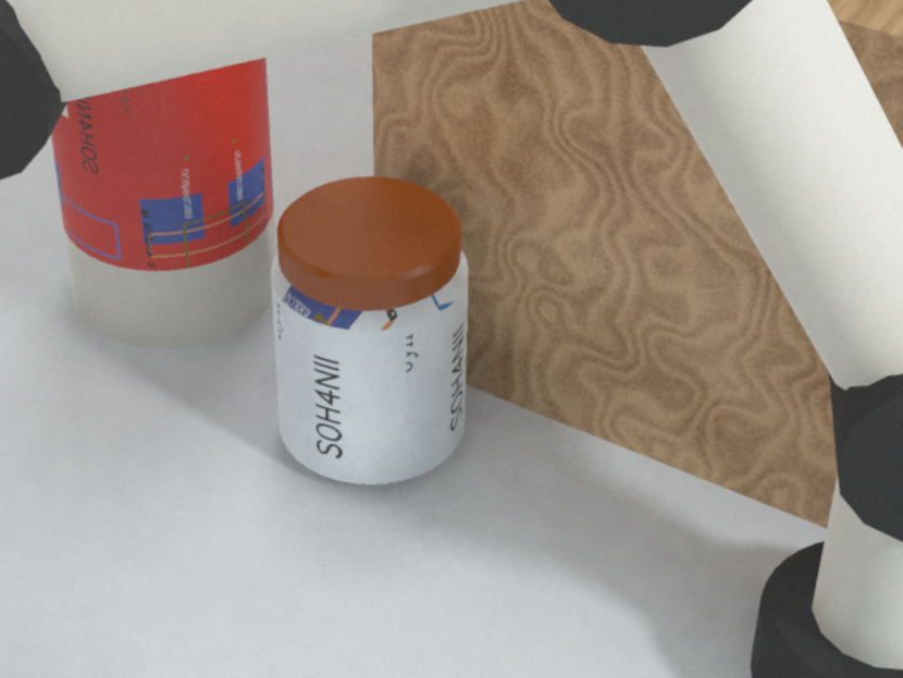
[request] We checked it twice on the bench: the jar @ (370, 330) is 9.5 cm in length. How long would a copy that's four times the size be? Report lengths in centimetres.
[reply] 38 cm.
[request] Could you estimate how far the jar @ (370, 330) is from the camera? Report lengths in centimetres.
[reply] 53.5 cm.
